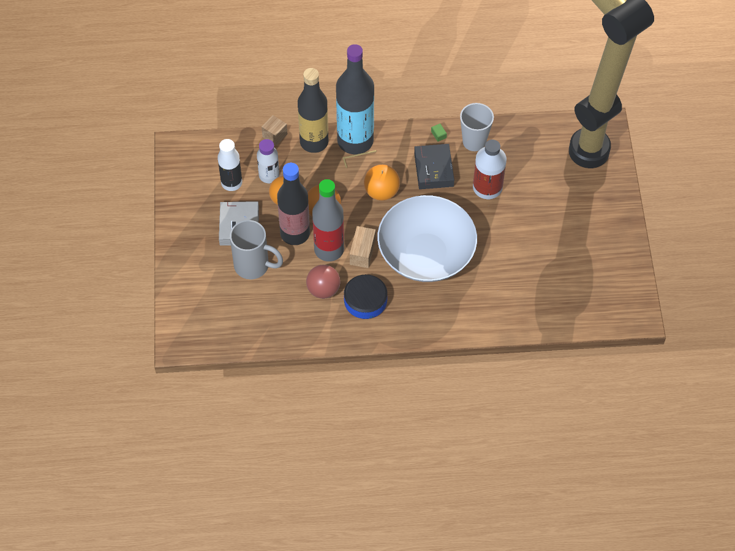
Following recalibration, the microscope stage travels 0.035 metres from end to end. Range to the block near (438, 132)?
Somewhere near 3.36 metres.
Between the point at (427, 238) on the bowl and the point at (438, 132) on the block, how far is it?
Straight line: 0.25 metres.
